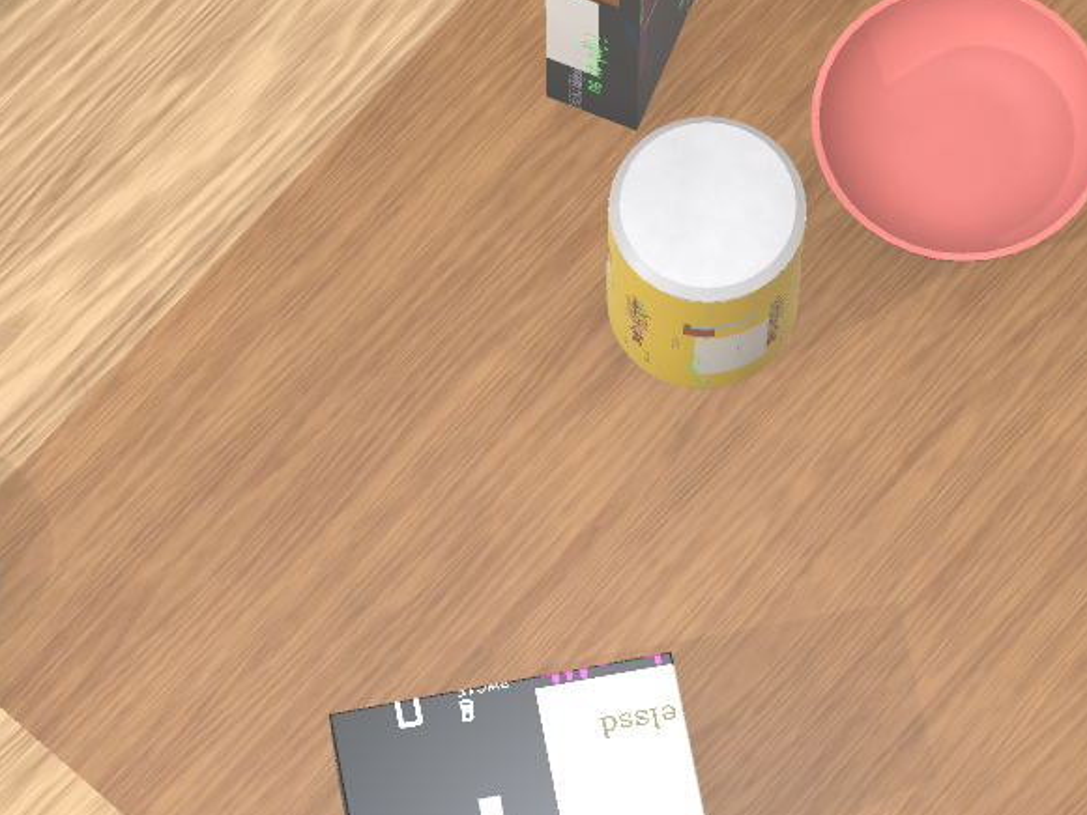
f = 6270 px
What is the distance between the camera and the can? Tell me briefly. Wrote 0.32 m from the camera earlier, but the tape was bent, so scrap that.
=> Along the camera's viewing axis, the can is 2.34 m out.
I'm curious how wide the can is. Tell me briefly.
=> For the can, the width is 0.07 m.
